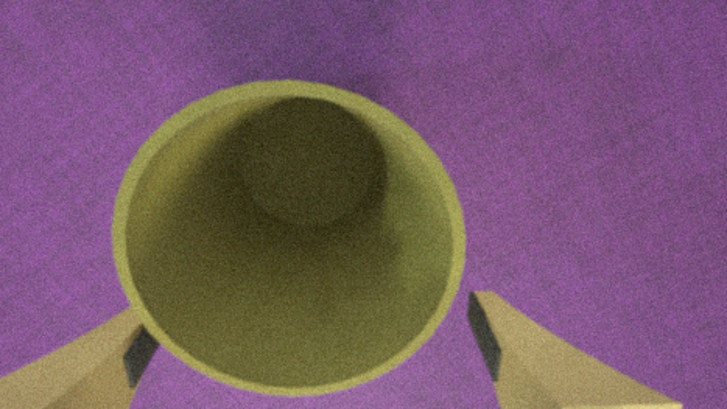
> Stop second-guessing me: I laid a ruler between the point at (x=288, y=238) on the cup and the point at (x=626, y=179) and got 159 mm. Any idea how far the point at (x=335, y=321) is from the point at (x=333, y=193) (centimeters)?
Straight line: 7 cm.
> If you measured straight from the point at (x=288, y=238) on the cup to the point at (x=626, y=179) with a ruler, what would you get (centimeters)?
Using the given value, 15.9 cm.
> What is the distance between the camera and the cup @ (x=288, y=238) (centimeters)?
The depth is 21.3 cm.
